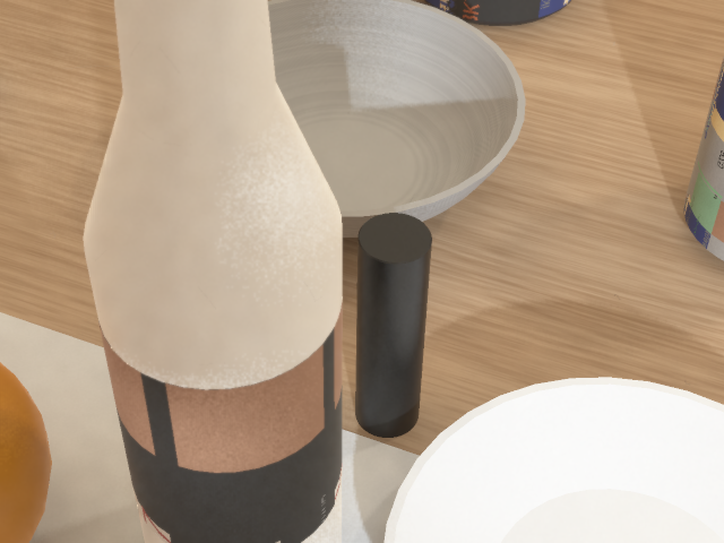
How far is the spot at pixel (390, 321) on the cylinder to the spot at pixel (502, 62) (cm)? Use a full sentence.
Going straight from the spot at pixel (390, 321) on the cylinder to the spot at pixel (502, 62) covers 16.7 cm.
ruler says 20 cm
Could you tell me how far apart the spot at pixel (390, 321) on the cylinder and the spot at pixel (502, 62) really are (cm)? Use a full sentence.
The 3D distance between the spot at pixel (390, 321) on the cylinder and the spot at pixel (502, 62) comes to 20 cm.
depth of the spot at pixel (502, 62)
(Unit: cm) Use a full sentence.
Along the camera's viewing axis, the spot at pixel (502, 62) is 59.6 cm out.
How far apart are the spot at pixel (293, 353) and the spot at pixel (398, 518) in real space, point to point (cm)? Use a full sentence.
The 3D distance between the spot at pixel (293, 353) and the spot at pixel (398, 518) comes to 12.5 cm.
